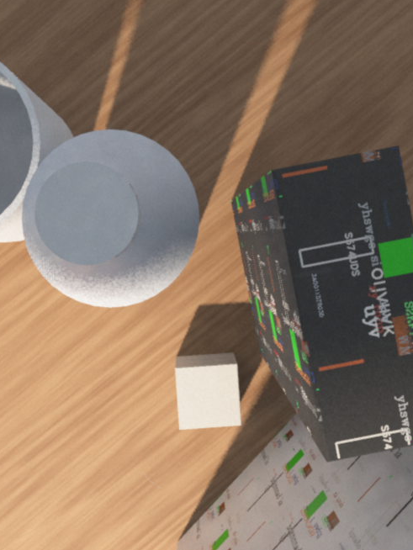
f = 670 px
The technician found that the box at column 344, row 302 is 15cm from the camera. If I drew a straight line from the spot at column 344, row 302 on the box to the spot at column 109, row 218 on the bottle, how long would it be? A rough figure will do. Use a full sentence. The spot at column 344, row 302 on the box and the spot at column 109, row 218 on the bottle are 5cm apart.
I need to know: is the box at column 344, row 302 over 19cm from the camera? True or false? false
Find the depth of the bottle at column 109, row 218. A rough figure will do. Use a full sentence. Measured from the camera, the bottle at column 109, row 218 is 14cm away.
